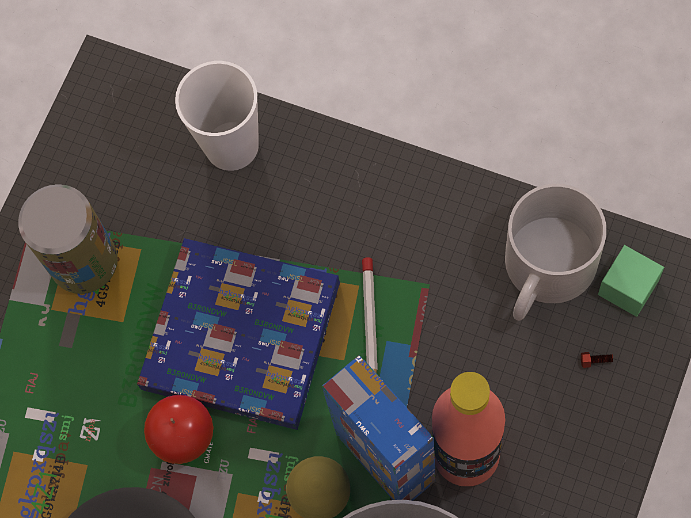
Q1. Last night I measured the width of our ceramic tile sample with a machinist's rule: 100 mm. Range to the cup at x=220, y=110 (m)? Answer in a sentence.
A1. Seen from the camera, the cup at x=220, y=110 lies at a depth of 1.51 metres.

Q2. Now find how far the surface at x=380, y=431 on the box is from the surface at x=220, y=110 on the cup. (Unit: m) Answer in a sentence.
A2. The 3D distance between the surface at x=220, y=110 on the cup and the surface at x=380, y=431 on the box comes to 0.41 metres.

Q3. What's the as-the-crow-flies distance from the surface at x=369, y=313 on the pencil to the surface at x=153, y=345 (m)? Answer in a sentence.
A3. Taking depth into account, the surface at x=369, y=313 on the pencil and the surface at x=153, y=345 are 0.2 metres apart.

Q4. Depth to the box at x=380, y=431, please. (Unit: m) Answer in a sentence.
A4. Relative to the camera, the box at x=380, y=431 sits at a depth of 1.25 metres.

